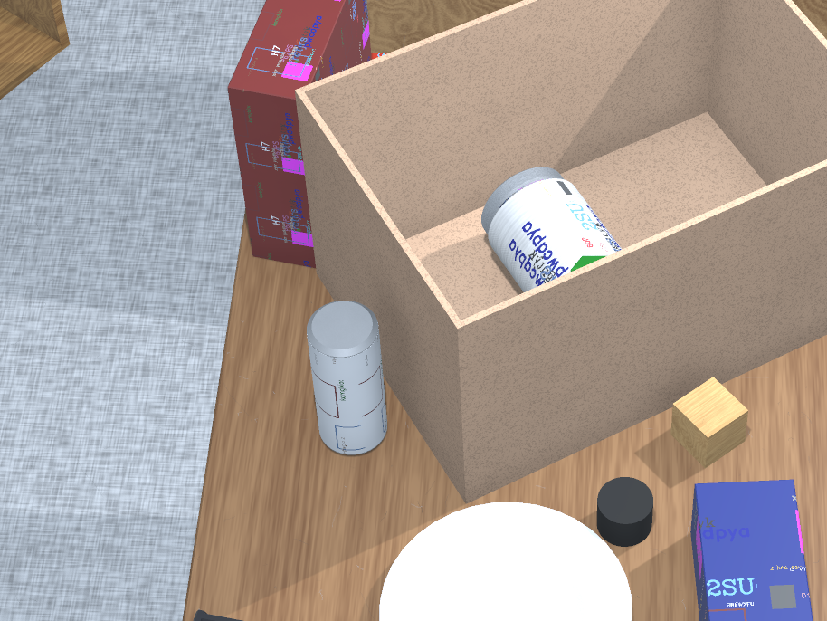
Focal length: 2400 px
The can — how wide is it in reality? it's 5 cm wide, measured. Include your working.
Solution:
Real size ≈ 5.0 cm (as stated)
So the width is 5.0 cm.
